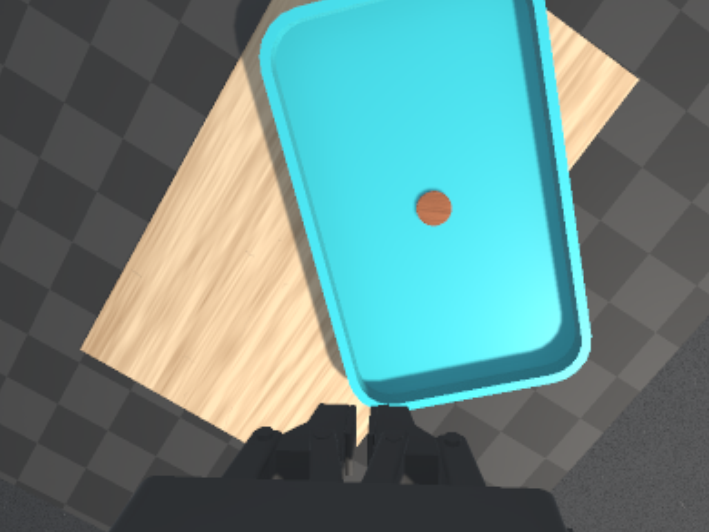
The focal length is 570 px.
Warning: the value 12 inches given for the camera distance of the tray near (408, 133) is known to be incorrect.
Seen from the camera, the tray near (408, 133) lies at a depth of 16 inches.
